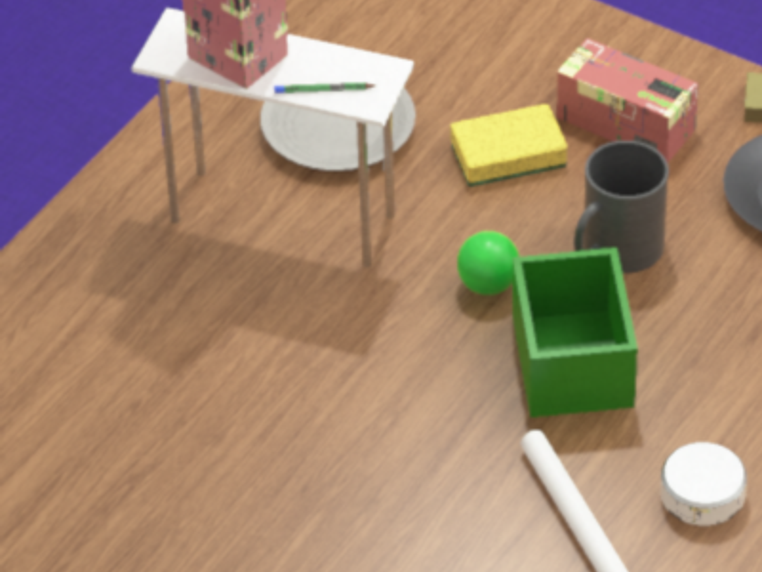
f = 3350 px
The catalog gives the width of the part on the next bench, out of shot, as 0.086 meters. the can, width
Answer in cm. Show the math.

Depth ≈ 330.0 cm
Edges: (661, 484), (745, 484)
Span in the image = 745 − 661 = 84 px
Real span = depth × span in the image / focal length = 330.0 × 84 / 3350 = 8.3 cm
